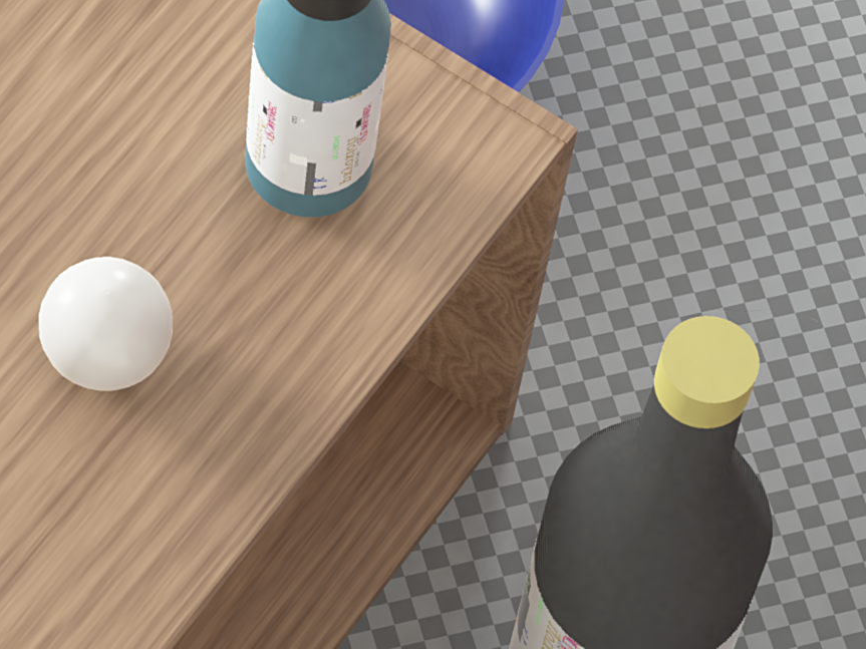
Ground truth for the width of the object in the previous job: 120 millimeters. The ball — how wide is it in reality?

Measured across, the ball comes to 42 millimeters.

